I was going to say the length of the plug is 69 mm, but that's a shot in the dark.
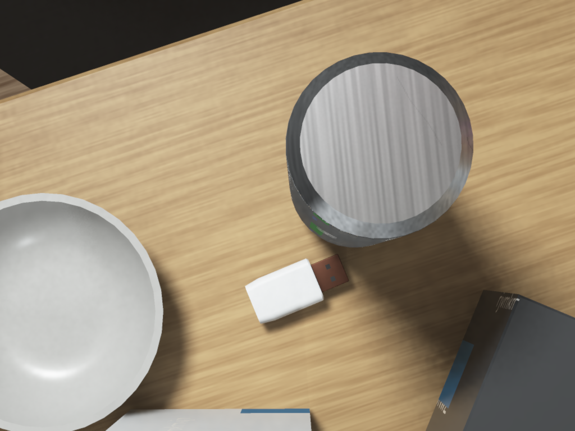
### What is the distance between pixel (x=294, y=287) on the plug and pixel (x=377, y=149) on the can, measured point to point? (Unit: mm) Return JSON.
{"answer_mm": 133}

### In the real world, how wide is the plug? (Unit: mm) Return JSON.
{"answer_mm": 18}

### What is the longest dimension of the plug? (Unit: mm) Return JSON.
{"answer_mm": 39}

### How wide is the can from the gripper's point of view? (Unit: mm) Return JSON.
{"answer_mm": 53}

